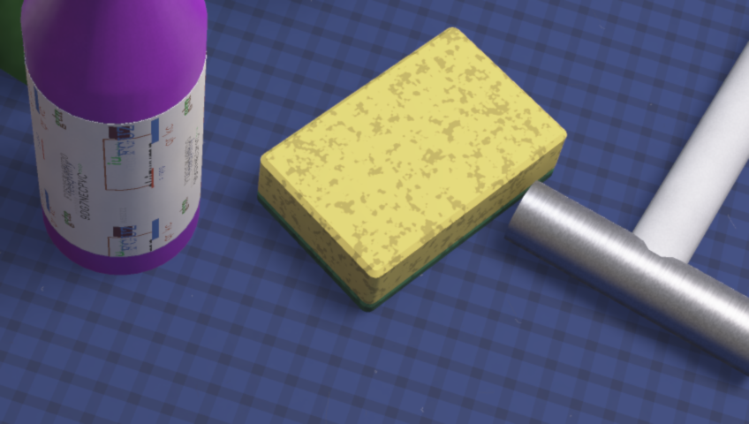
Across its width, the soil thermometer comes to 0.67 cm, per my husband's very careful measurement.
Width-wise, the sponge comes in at 7.3 cm.
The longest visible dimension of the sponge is 10.9 cm.
